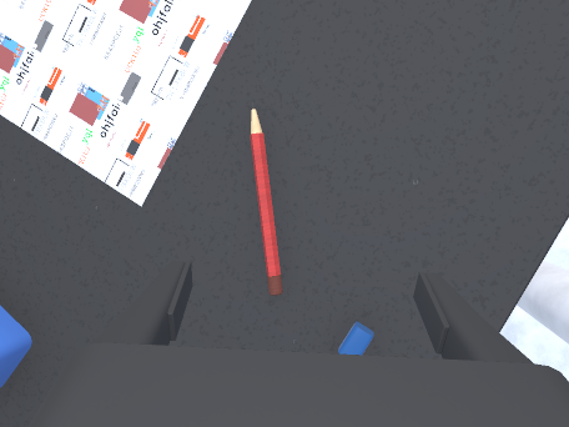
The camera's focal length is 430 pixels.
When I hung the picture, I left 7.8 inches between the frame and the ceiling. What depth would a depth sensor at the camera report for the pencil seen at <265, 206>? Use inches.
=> about 11.9 inches
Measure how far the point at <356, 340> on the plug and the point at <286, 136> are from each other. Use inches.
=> about 5.8 inches
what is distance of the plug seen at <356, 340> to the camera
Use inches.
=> about 11.5 inches
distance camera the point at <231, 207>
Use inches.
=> about 12.5 inches
